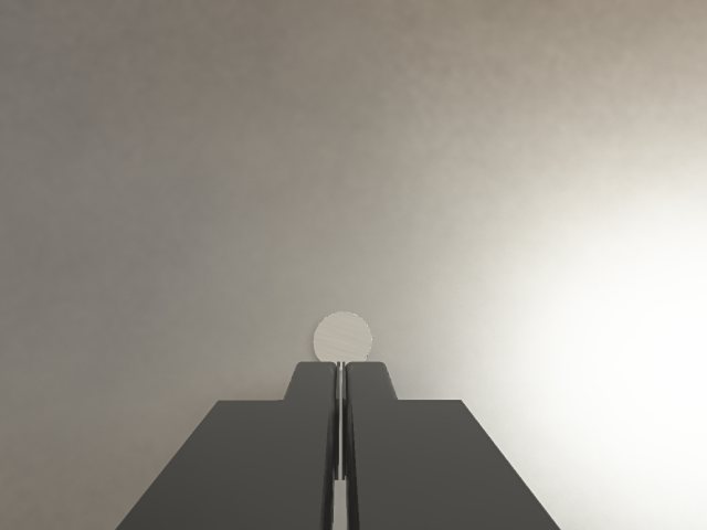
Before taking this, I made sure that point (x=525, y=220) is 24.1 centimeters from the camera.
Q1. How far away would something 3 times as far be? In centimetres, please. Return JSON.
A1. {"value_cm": 72.3}

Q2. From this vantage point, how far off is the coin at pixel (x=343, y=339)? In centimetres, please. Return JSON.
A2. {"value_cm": 22.5}

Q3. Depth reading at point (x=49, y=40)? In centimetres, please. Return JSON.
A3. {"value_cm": 36}

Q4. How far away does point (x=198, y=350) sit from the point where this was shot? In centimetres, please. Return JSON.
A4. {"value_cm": 23.6}

